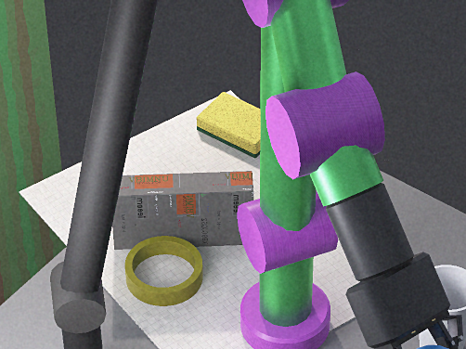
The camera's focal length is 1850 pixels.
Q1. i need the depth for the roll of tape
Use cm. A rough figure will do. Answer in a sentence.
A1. The distance between the lens and the roll of tape is 218 centimeters.

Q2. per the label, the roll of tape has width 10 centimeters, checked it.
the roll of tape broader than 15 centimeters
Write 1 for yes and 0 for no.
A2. 0

